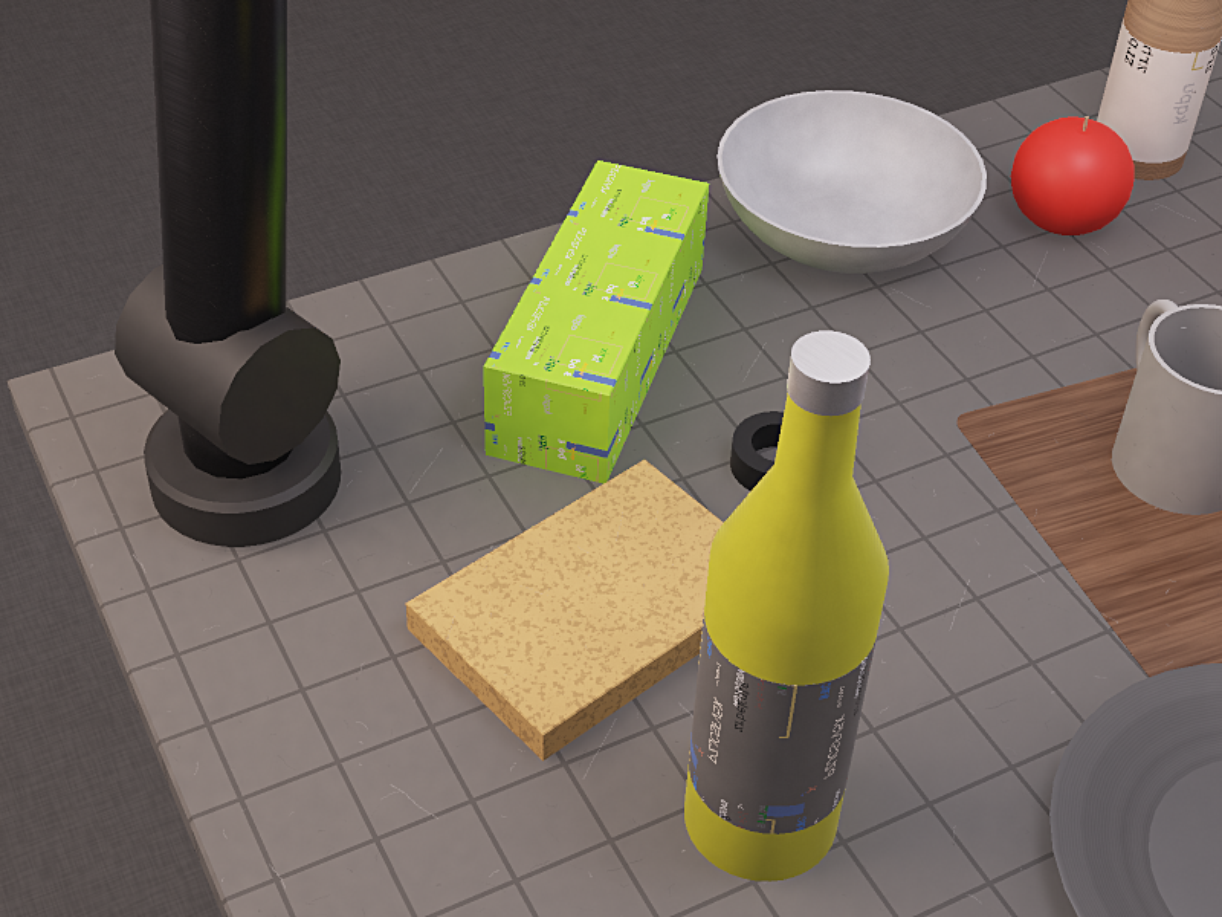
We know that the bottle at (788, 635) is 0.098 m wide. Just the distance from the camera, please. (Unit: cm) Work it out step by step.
Actual size ≈ 9.8 cm, as given
Edge pixels: (707, 588), (879, 623)
Size in the image = sqrt((879 - 707)^2 + (623 - 588)^2) = 176 px
Focal length ≈ 1810 px
Depth = focal length * actual size / size in the image = 1810 * 9.8 / 176 = 100.8 cm
